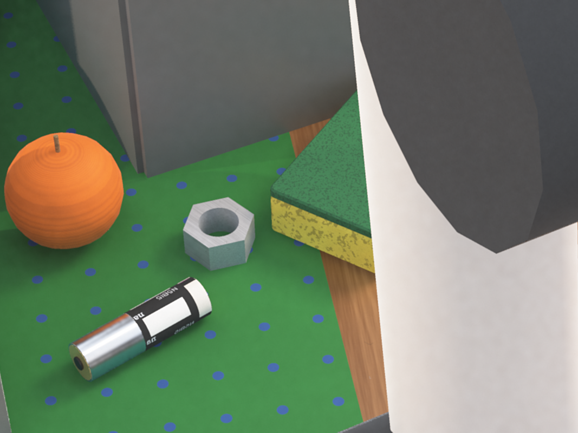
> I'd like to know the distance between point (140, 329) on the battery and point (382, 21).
45.4 cm
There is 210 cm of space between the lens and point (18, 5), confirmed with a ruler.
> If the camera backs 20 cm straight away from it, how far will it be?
230 cm
